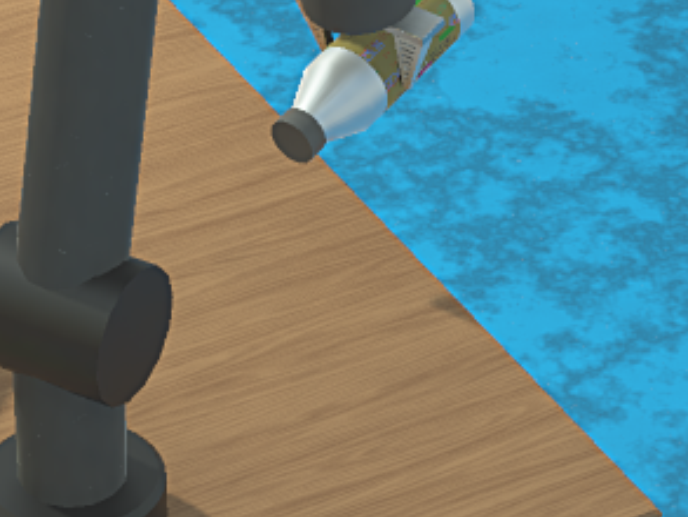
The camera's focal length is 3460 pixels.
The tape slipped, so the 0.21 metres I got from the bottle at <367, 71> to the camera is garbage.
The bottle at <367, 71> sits 1.99 metres from the camera.
